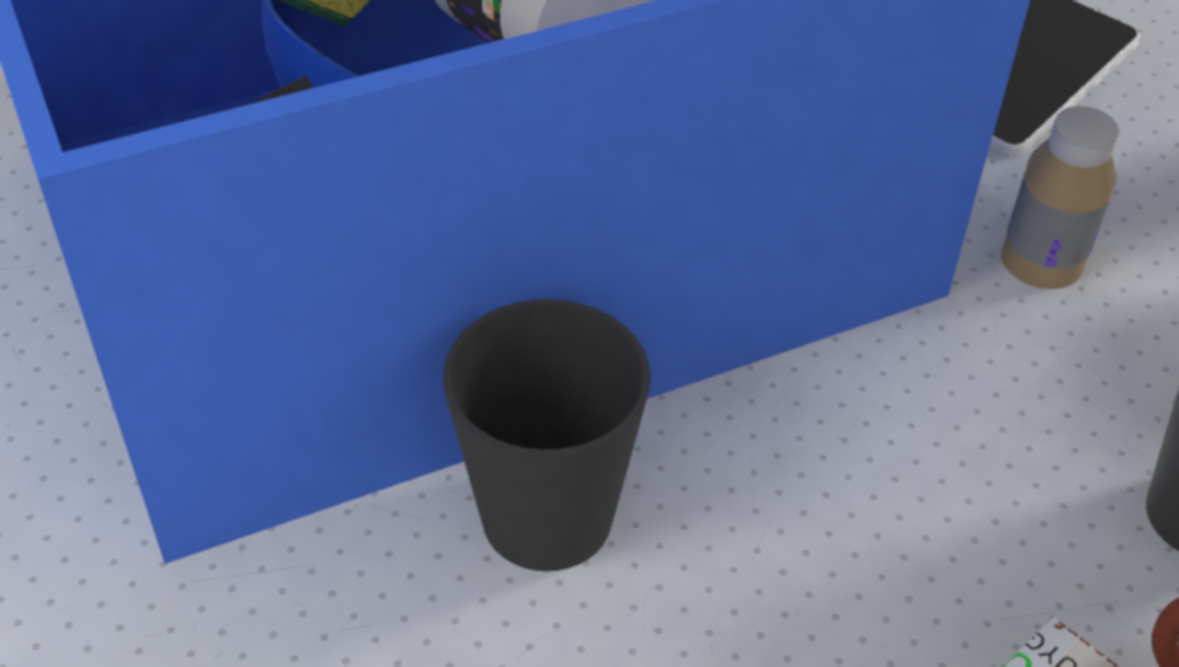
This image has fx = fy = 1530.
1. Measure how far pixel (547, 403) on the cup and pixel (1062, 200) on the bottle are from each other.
27.3 centimeters
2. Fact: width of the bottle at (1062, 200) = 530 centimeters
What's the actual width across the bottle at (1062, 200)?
That 530 centimeters doesn't fit this picture. I'd estimate 4.2 centimeters.
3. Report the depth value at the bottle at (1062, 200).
73.5 centimeters
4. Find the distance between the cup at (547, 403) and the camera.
66.6 centimeters
